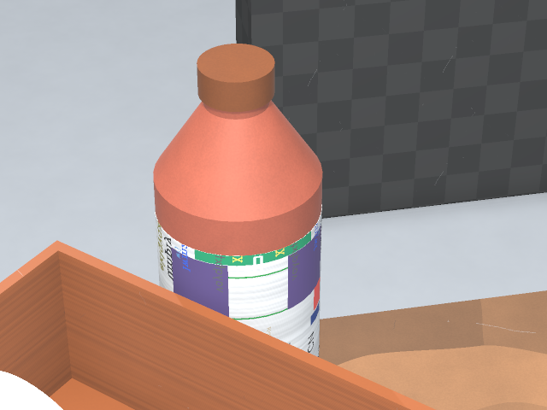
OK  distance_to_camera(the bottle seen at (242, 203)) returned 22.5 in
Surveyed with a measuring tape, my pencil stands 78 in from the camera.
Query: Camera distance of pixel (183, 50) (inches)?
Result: 100.7
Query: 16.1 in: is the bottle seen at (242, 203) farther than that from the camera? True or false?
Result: true
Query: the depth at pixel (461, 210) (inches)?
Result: 85.4
